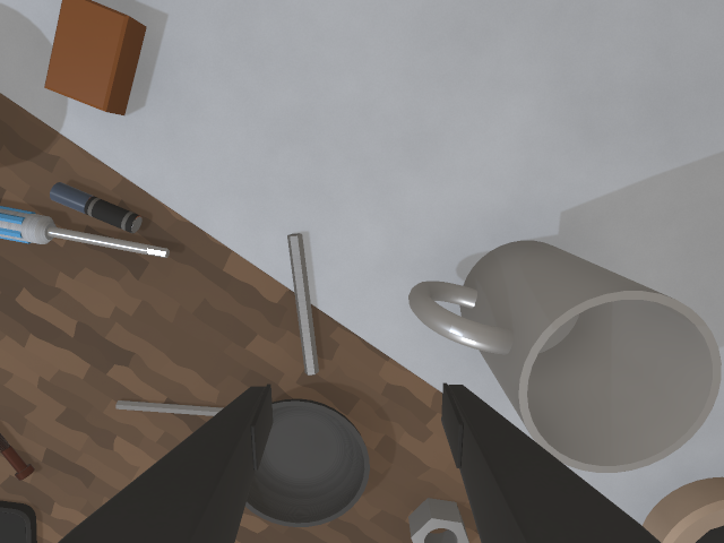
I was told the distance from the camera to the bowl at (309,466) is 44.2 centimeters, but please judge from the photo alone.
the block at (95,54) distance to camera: 20.3 centimeters
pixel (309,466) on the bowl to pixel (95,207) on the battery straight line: 19.1 centimeters
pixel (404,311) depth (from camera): 25.2 centimeters
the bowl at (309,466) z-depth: 27.2 centimeters
